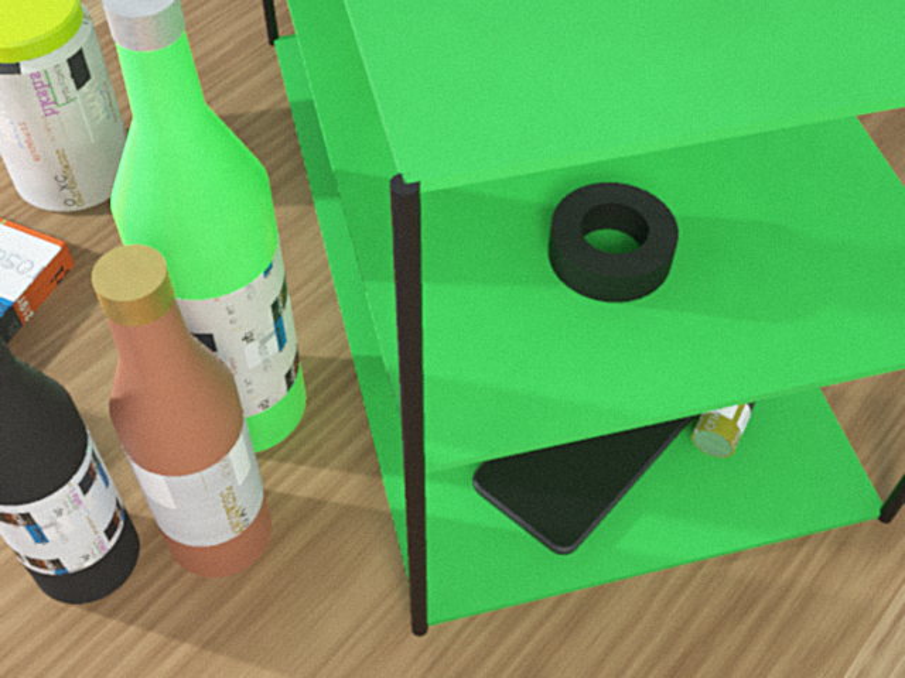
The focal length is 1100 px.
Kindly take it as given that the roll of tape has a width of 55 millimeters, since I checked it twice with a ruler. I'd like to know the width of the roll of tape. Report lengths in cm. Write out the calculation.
True size = 5.5 cm (from the question)
No estimate is needed, so the answer is 5.5 cm.
